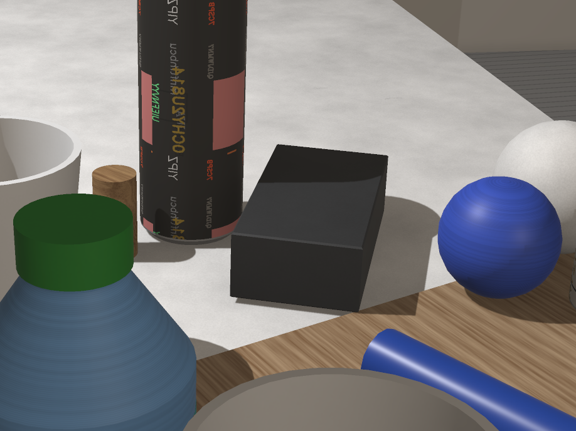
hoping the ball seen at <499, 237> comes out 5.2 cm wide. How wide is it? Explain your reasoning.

Distance ≈ 53.8 cm
Edges: (443, 262), (556, 212)
Apparent size = sqrt((556 - 443)^2 + (262 - 212)^2) = 124 px
Focal length ≈ 1190 px
Actual size = distance * apparent size / focal length = 53.8 * 124 / 1190 = 5.6 cm
